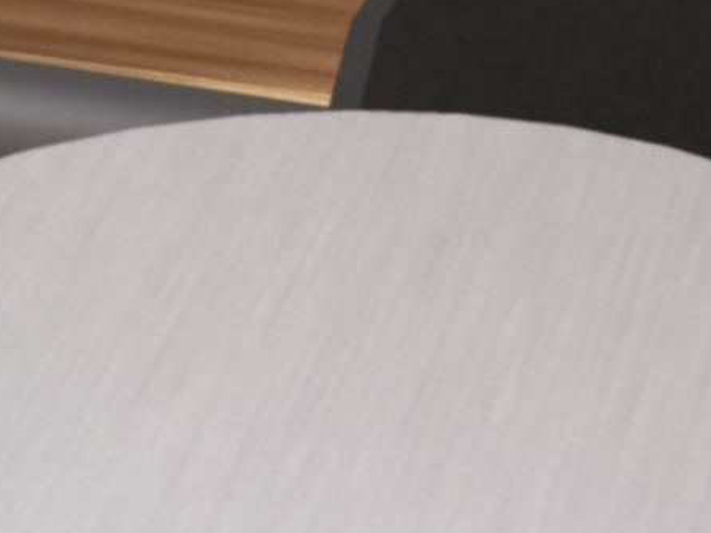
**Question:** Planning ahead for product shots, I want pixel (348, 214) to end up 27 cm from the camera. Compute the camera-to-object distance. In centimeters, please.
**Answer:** Approximately 23 cm.

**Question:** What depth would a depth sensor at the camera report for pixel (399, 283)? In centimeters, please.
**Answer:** It's roughly 22 cm from the lens.

